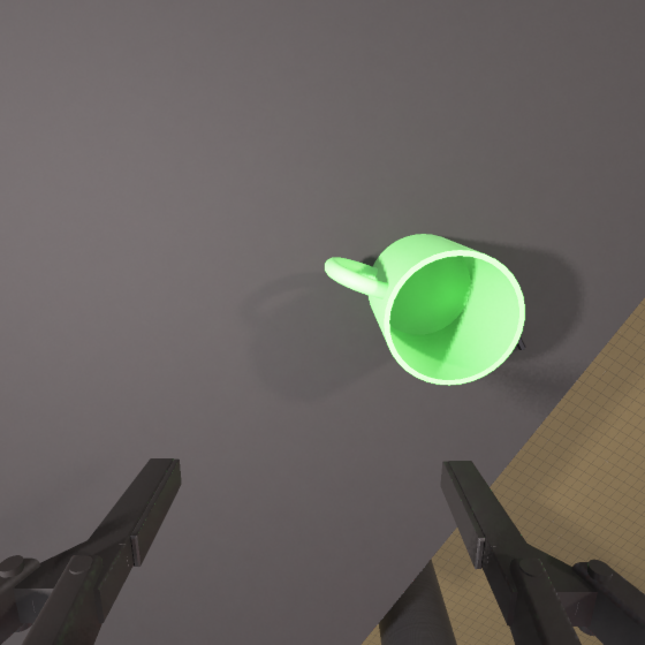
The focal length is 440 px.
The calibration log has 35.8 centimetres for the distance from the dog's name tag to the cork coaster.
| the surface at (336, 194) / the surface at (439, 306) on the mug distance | 11.2 centimetres |
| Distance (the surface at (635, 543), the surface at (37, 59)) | 175.7 centimetres |
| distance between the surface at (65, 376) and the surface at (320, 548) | 26.3 centimetres |
